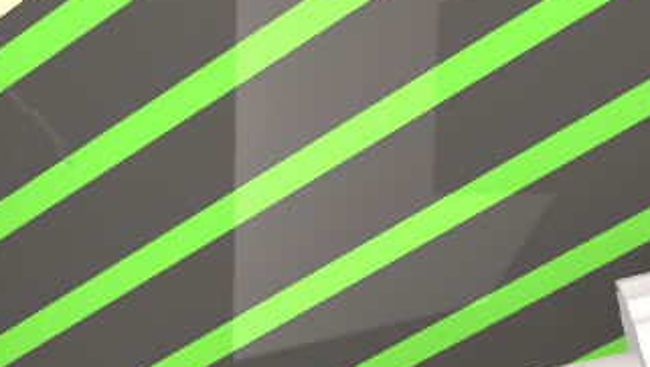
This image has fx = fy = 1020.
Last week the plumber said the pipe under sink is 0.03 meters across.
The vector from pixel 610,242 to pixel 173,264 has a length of 0.056 meters.
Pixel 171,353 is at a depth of 0.139 meters.
